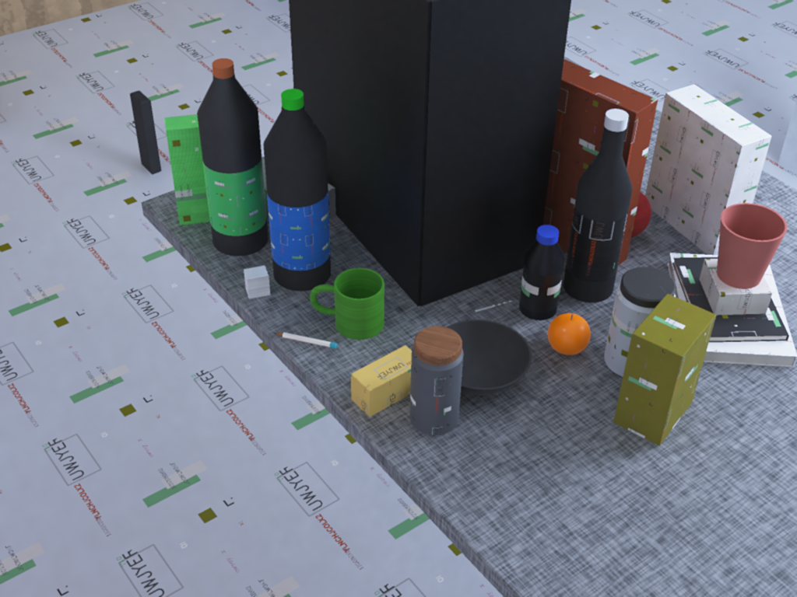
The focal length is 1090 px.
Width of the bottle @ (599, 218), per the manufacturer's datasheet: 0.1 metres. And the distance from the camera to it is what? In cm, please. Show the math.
True size ≈ 10.0 cm (given)
Edge pixels: (575, 200), (628, 210)
Size in pixels = √((628 − 575)² + (210 − 200)²) = 54 px
Distance = focal length × true size / size in pixels = 1090 × 10.0 / 54 = 201.9 cm
